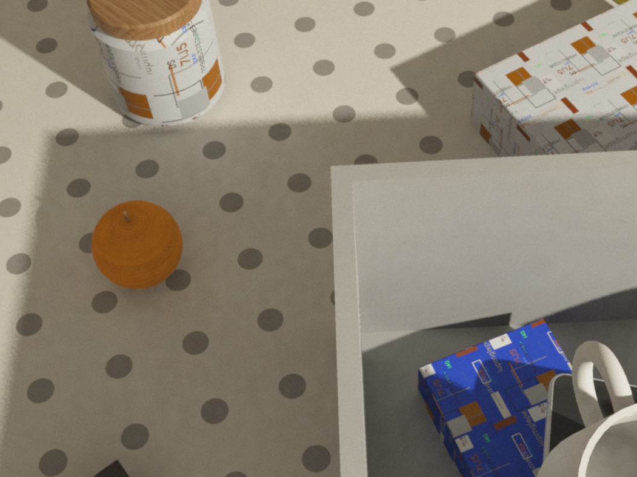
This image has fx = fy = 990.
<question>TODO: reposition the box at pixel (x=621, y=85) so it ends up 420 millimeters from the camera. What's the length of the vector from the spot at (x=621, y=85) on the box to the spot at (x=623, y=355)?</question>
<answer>Roughly 193 millimeters.</answer>
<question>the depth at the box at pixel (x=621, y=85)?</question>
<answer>Around 691 millimeters.</answer>
